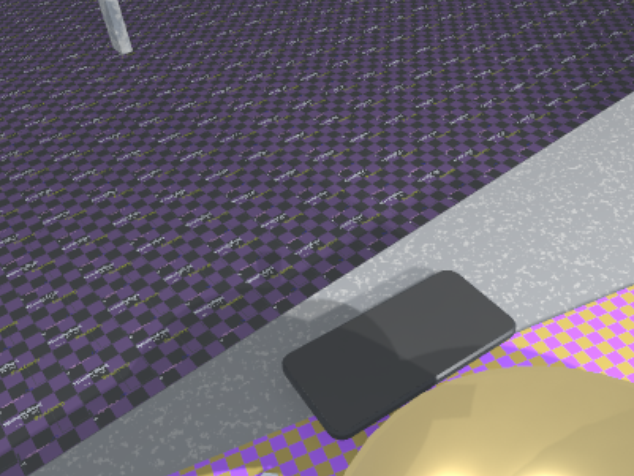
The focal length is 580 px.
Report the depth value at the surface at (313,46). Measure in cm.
282.3 centimeters
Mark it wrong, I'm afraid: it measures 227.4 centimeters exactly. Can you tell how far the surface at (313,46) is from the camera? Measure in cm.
227.4 centimeters
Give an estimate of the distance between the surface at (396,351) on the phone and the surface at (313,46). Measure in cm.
214 centimeters
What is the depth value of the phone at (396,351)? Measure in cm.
28.5 centimeters
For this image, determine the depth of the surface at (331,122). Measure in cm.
184.1 centimeters
